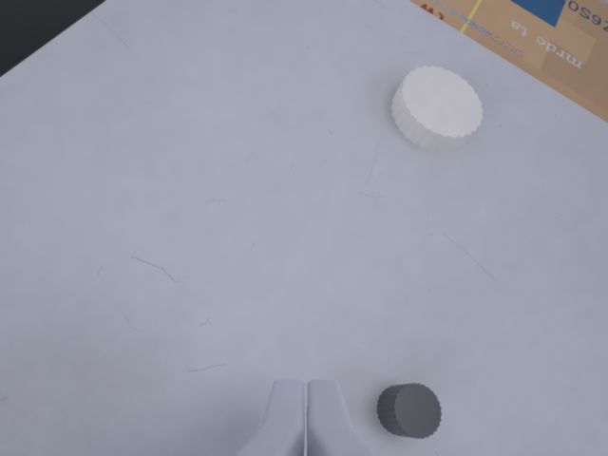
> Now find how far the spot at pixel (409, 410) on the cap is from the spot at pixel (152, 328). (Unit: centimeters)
About 9.4 cm apart.
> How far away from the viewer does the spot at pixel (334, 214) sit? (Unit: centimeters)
Maybe 18.4 cm.
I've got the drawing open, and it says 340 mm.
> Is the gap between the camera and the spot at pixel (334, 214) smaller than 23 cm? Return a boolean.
False
